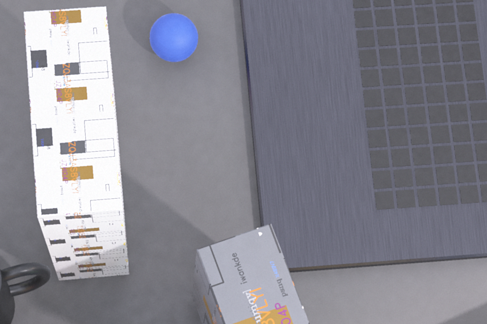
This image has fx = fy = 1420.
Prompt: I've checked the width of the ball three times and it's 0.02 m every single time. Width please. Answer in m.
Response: 0.02 m

